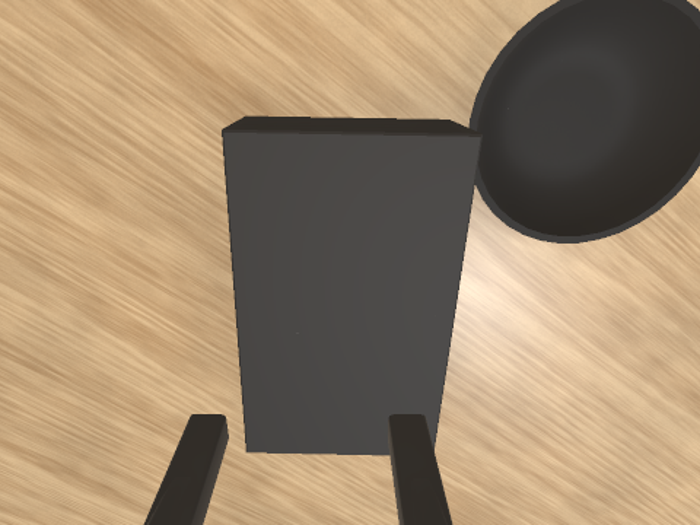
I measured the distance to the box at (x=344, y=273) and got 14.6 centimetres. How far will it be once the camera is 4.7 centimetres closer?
That would be 9.9 centimetres.
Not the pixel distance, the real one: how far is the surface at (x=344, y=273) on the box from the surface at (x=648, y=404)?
I get 18.1 centimetres.
